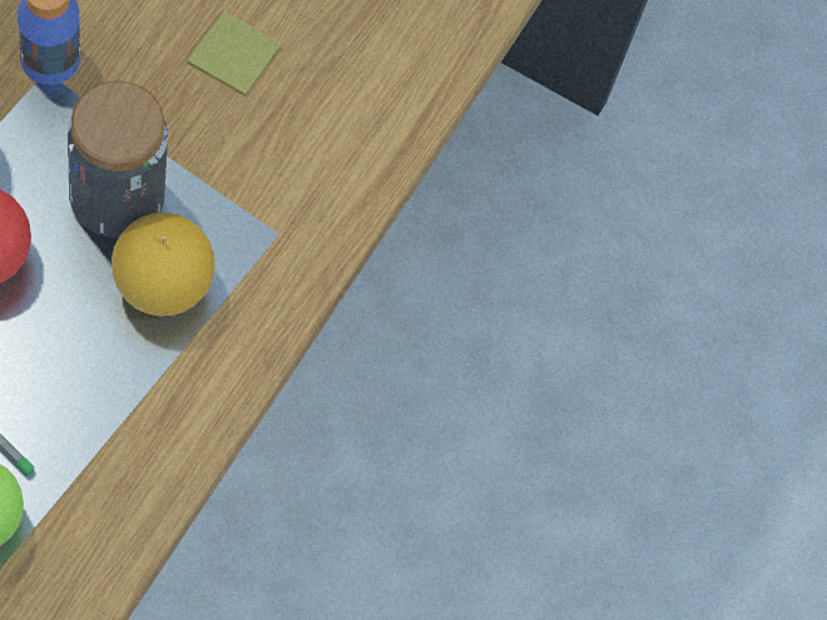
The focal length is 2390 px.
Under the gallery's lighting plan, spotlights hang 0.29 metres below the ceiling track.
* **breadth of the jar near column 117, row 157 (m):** 0.07
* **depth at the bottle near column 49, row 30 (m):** 1.69
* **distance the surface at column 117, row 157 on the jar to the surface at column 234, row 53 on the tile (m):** 0.2
